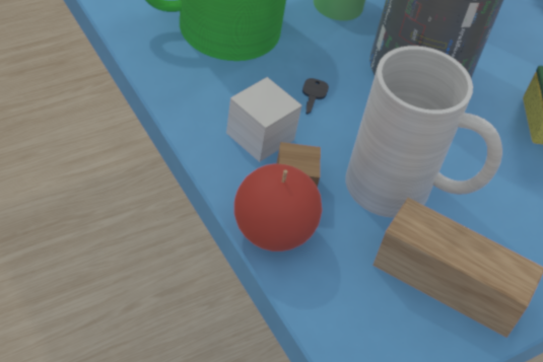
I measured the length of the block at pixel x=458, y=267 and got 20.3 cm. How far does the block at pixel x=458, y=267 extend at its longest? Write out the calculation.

Physical span: about 20.3 cm, as given
There's nothing to calculate: the length is 20.3 cm.
